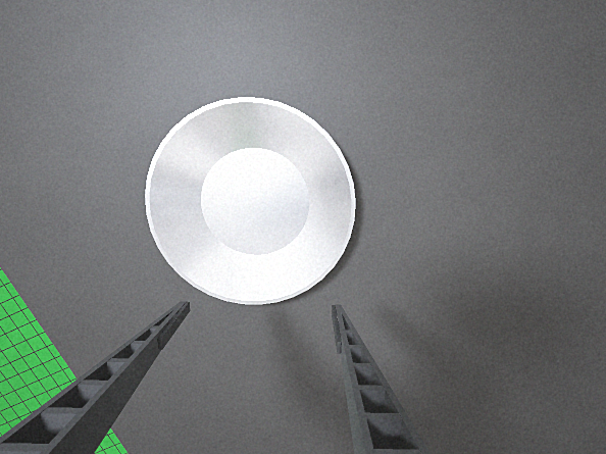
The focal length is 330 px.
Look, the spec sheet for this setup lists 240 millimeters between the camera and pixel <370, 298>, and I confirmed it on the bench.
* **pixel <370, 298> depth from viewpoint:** 240 millimeters
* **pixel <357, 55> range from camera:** 203 millimeters
